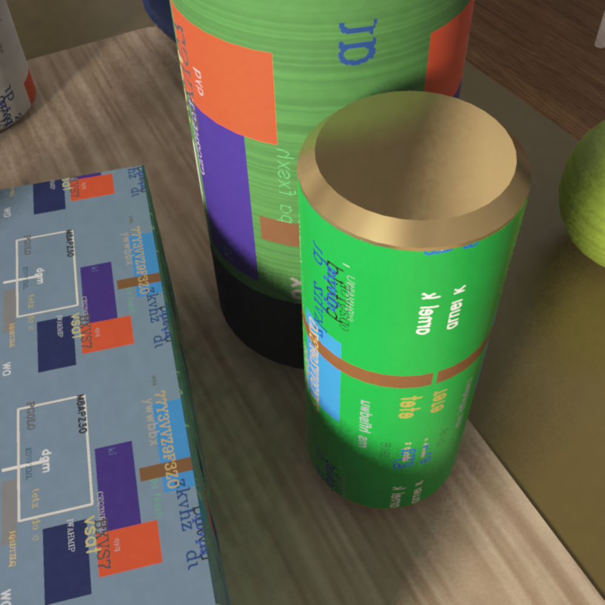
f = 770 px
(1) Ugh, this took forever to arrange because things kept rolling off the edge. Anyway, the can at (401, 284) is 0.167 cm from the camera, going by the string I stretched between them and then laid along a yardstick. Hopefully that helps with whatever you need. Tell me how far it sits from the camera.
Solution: 0.167 cm can't be right. It looks like about 0.167m.
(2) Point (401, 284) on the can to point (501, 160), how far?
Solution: I'd say 0.035m.
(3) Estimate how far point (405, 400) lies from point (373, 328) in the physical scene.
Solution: They're about 0.031m apart.
